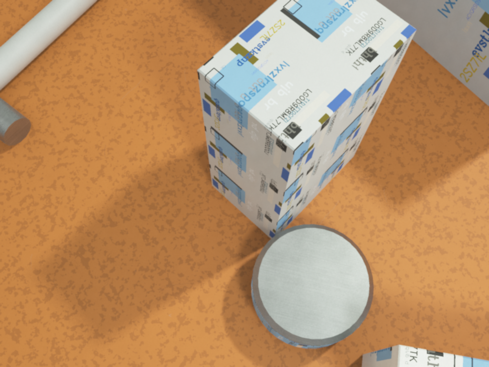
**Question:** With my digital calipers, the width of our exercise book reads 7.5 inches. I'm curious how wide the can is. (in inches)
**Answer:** 3.4 inches

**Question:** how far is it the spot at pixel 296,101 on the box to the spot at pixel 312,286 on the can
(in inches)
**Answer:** 6 inches

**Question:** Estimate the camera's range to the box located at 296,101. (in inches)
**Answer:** 10.5 inches

